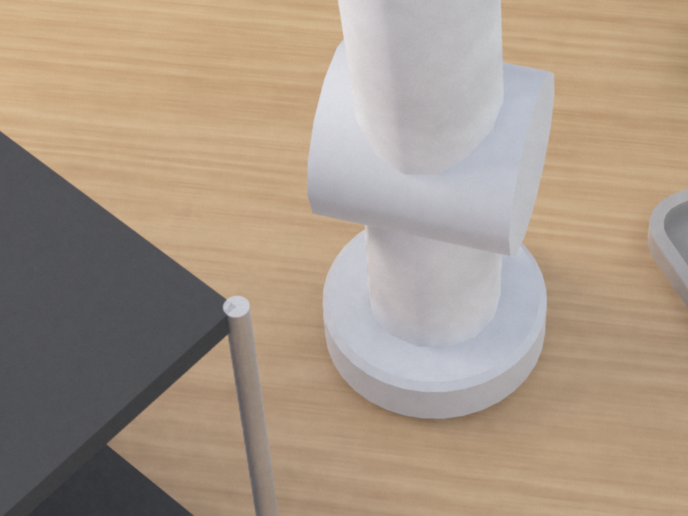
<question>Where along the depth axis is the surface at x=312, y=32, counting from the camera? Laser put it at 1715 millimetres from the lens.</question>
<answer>1715 millimetres from the camera.</answer>
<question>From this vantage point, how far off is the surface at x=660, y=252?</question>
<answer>That's 1541 millimetres.</answer>
